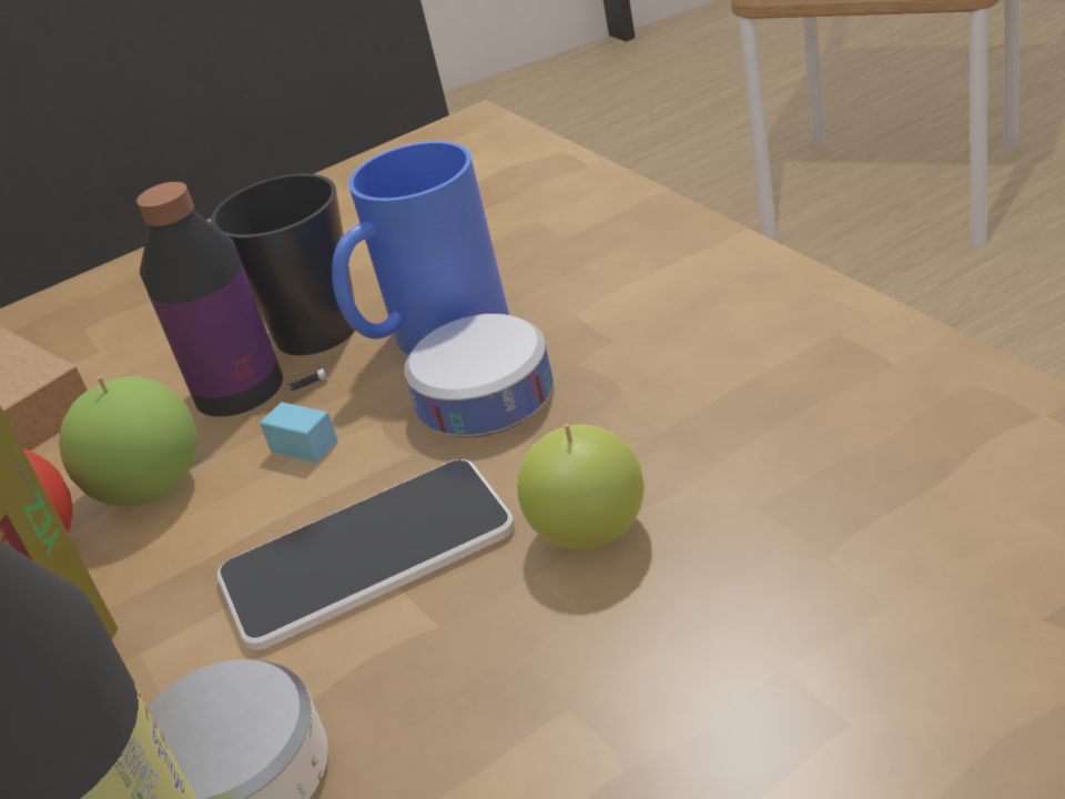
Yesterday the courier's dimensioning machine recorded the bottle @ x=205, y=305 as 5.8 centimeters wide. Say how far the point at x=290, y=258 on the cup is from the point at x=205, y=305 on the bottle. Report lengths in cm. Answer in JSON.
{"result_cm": 6.5}

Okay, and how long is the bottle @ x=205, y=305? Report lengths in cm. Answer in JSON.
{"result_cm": 15}

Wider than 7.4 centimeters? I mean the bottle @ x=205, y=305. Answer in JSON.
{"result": false}

